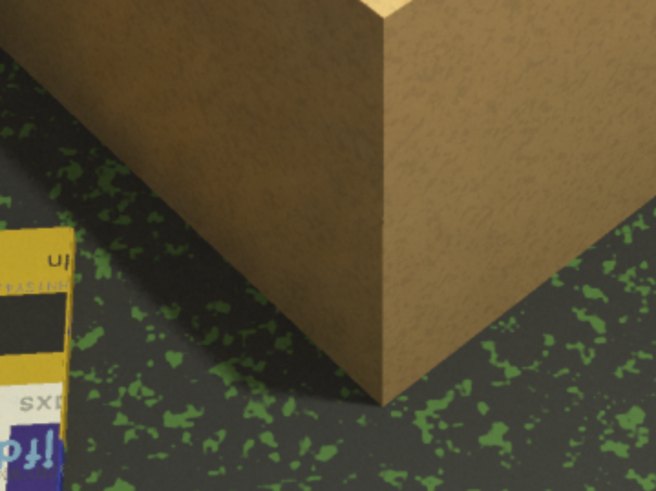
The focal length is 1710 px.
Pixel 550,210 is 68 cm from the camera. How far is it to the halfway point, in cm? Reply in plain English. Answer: Going by the figure you gave, it's 34 cm.
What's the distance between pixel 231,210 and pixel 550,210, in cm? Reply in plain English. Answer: I get 12.9 cm.
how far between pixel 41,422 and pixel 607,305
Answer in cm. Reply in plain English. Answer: Straight line: 23.7 cm.
